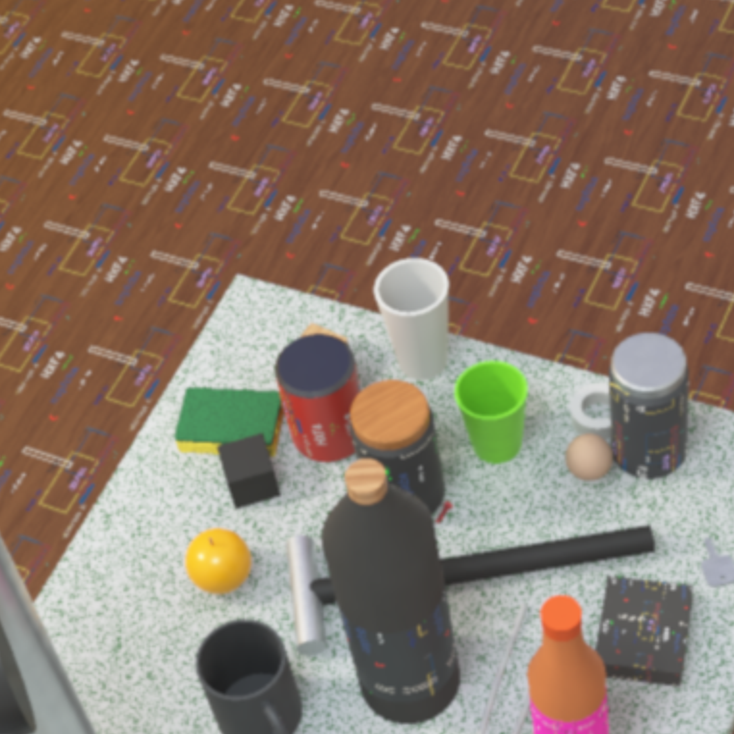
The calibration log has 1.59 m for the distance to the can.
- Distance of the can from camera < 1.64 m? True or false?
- true
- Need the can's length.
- about 0.11 m
